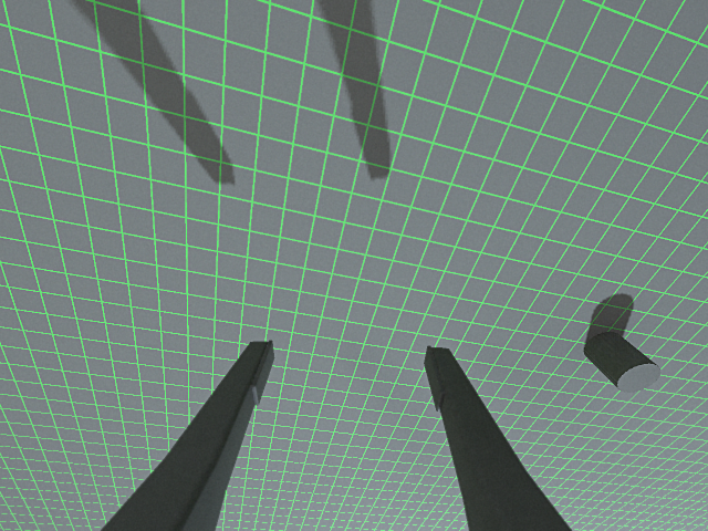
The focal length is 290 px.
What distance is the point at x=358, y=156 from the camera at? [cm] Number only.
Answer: 12.7
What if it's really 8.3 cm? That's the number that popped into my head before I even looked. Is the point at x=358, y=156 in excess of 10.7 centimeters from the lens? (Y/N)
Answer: Y
